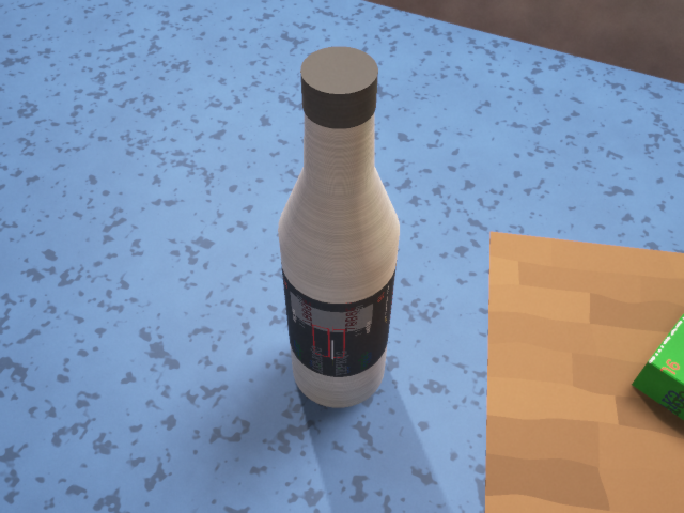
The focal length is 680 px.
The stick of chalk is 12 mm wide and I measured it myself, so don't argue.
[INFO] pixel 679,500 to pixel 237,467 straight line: 255 mm
